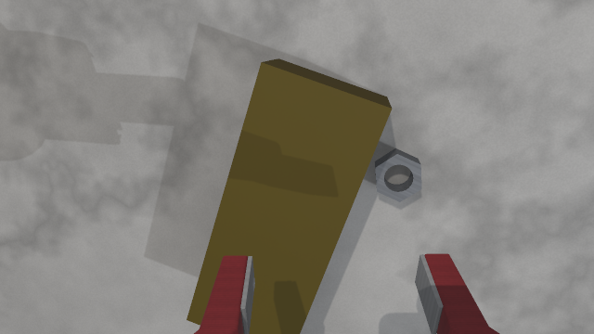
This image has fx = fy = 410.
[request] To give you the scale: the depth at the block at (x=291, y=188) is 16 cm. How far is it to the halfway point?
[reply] 8 cm
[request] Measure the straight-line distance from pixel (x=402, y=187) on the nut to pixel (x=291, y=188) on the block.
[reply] 5.2 cm
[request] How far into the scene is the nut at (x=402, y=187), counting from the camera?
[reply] 18.1 cm
